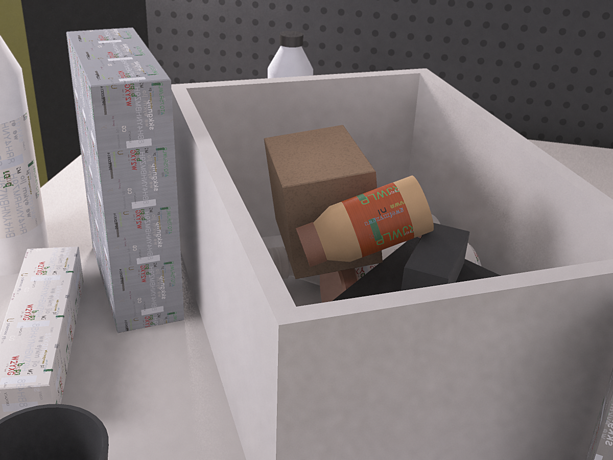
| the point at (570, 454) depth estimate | 20 inches |
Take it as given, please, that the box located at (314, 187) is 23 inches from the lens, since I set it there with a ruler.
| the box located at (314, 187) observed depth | 23 inches |
